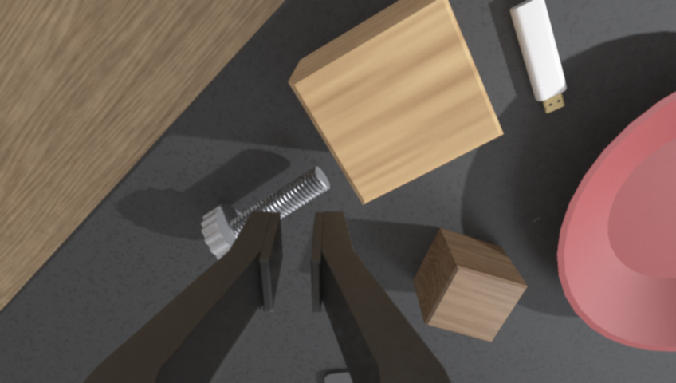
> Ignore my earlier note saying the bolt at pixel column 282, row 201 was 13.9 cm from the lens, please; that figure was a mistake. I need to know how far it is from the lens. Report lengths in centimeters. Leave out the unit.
18.2
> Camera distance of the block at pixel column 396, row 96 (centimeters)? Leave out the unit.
13.1
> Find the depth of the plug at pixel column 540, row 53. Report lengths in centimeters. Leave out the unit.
16.9
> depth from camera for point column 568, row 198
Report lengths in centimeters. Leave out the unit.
20.3
